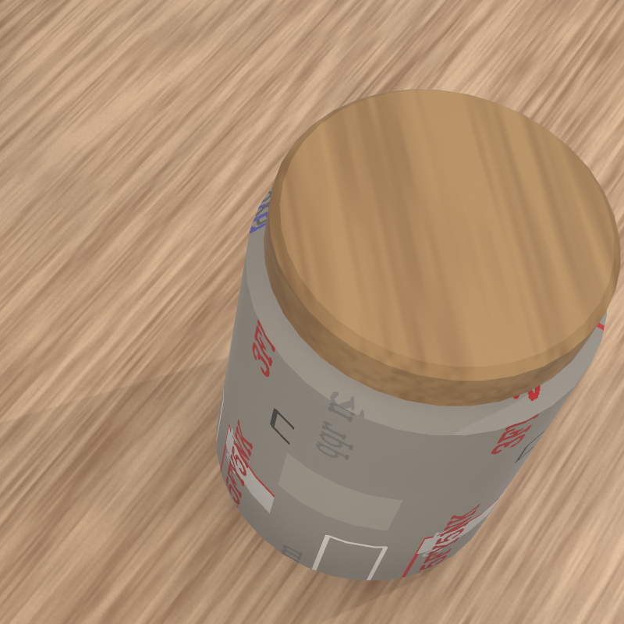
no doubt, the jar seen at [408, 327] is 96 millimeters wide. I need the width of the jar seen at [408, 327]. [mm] 96 millimeters
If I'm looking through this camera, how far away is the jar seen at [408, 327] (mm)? 326 millimeters
